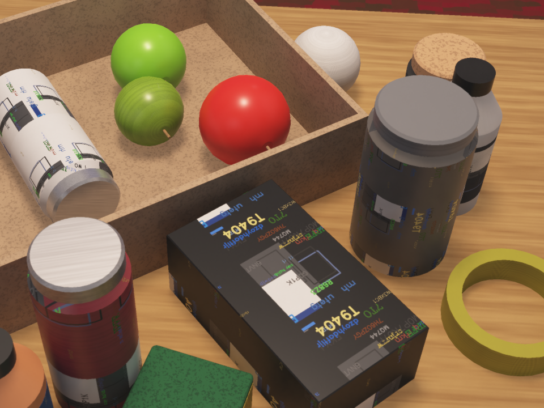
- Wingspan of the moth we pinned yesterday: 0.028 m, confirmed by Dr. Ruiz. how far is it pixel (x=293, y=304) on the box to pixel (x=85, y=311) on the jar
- 0.152 m
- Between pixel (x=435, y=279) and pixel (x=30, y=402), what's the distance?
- 0.328 m
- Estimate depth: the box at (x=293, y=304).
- 0.615 m
